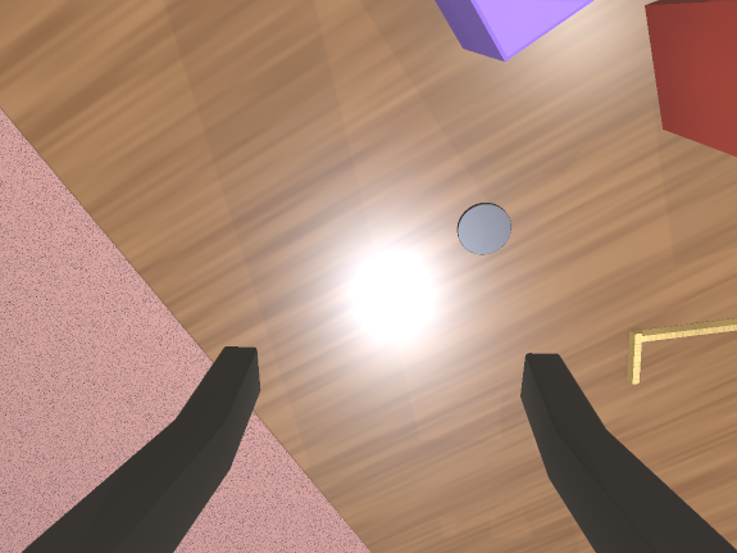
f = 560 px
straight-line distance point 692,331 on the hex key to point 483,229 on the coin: 3.8 in
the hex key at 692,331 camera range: 8.8 in
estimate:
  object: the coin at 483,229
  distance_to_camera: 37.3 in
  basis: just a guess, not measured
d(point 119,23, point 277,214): 3.1 in
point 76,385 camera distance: 47.1 in
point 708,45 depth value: 6 in
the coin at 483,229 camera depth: 8.2 in
